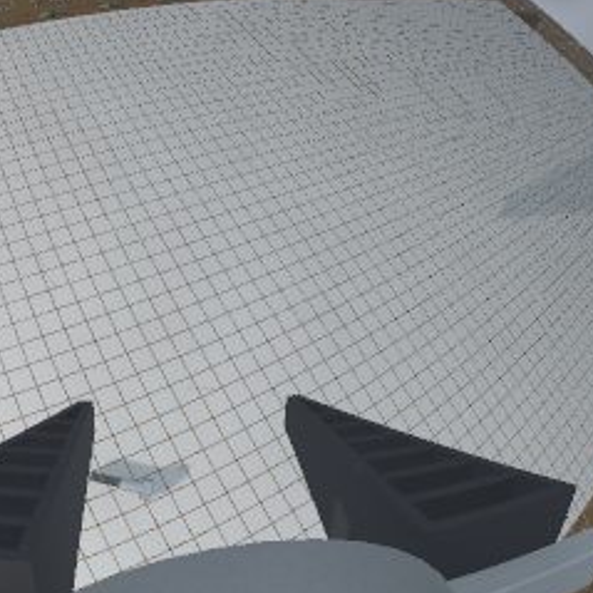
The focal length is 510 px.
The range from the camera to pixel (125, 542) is 20.4 cm.
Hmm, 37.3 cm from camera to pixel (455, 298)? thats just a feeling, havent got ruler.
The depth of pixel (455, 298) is 34.9 cm.
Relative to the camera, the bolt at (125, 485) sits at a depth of 20.9 cm.
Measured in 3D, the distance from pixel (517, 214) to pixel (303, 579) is 44.6 cm.
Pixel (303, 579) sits 4 cm from the camera.
